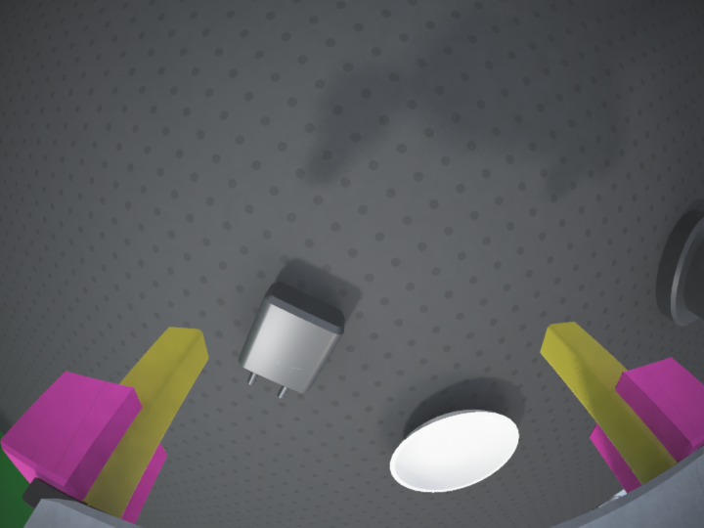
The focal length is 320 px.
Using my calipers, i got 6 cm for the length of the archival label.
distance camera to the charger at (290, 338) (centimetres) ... 15
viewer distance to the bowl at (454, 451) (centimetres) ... 20
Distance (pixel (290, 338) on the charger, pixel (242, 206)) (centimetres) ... 7
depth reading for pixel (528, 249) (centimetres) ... 15
